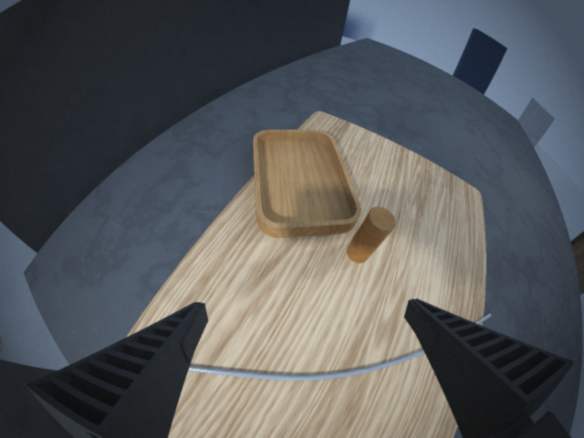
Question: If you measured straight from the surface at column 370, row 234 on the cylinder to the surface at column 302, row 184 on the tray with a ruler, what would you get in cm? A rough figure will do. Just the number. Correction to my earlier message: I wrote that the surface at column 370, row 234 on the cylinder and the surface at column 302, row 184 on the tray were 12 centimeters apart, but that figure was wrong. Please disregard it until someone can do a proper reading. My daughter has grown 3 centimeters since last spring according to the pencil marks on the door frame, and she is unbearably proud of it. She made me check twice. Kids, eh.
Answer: 13

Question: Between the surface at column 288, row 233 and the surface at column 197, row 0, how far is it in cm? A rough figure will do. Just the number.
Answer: 55

